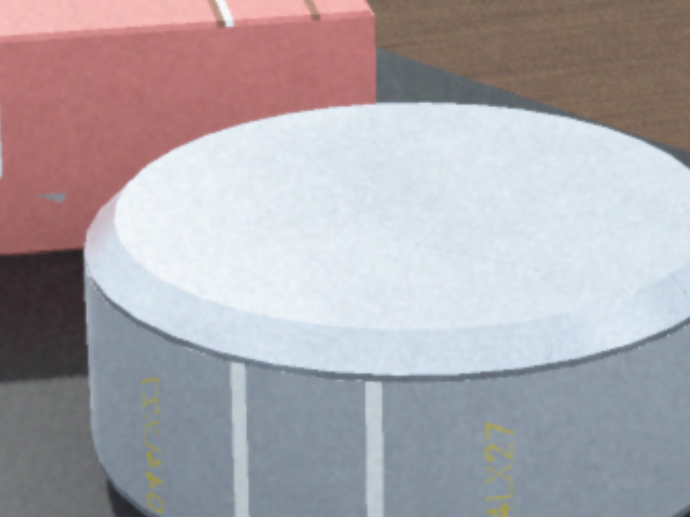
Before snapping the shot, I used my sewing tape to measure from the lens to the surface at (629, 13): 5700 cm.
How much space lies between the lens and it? 5700 cm can't be right. It looks like about 411.5 cm.
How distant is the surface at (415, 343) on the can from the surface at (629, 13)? 377 cm
